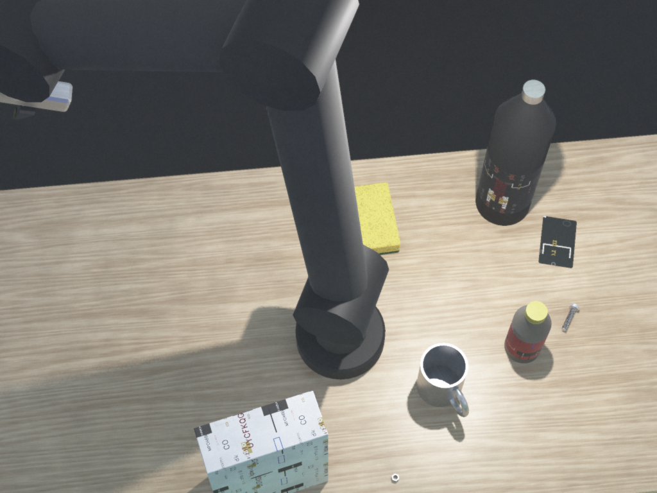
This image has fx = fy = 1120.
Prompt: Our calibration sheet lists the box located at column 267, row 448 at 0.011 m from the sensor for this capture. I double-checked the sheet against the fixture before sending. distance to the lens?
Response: That 0.011 m doesn't fit this picture. I'd estimate 1.39 m.

